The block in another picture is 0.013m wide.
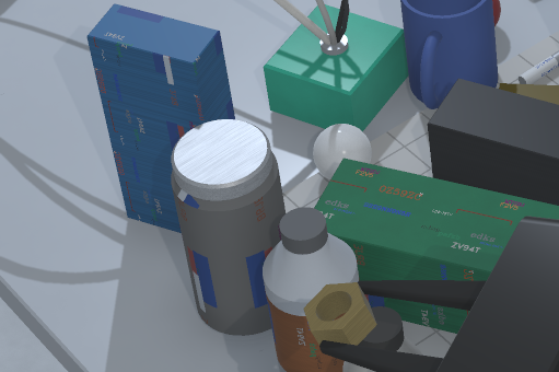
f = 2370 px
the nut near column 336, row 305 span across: 0.03m
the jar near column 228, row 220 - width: 0.07m
